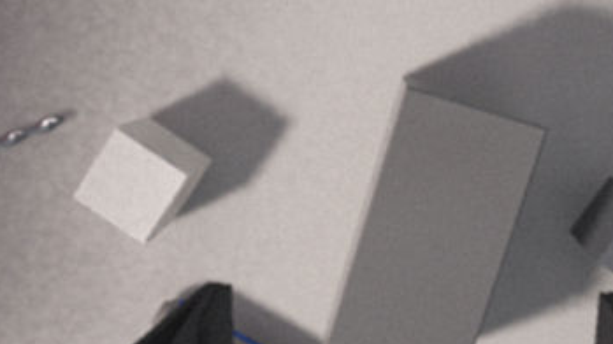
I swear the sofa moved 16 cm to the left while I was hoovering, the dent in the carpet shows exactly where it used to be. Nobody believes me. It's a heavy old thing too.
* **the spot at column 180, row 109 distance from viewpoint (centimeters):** 26
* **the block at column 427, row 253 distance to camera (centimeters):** 20
